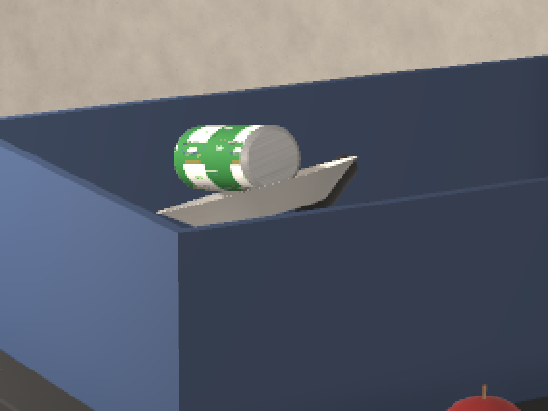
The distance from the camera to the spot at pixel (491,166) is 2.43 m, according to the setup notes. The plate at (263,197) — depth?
2.04 m.
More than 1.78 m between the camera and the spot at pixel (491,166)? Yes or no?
Yes.
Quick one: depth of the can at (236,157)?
2.1 m from the camera.
